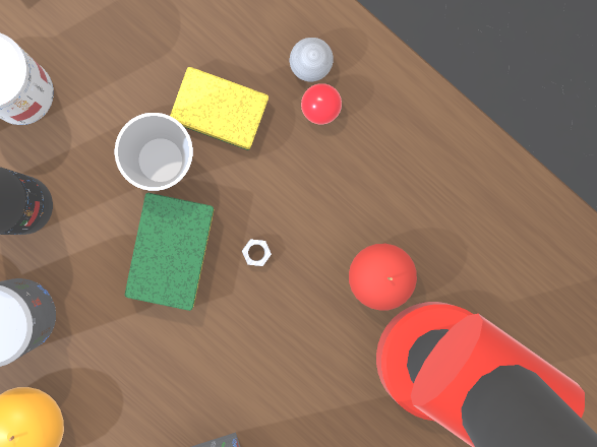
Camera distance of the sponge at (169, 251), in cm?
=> 78
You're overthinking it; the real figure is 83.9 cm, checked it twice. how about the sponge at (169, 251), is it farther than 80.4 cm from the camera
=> Yes.
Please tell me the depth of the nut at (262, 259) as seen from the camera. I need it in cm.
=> 87.3
